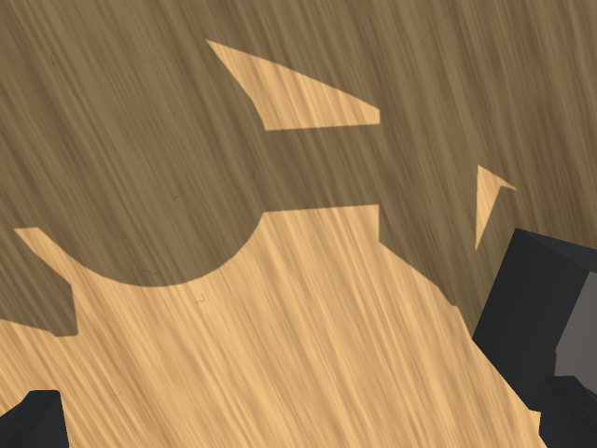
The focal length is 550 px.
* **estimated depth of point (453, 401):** 163 millimetres
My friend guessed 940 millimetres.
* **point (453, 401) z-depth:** 163 millimetres
